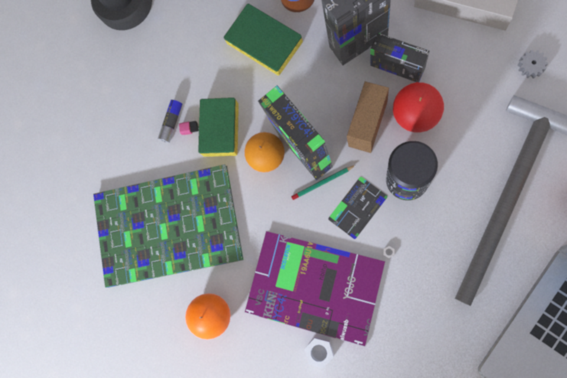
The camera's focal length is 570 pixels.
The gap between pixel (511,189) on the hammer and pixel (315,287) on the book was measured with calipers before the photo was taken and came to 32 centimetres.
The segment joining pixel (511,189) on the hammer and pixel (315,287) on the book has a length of 32 centimetres.
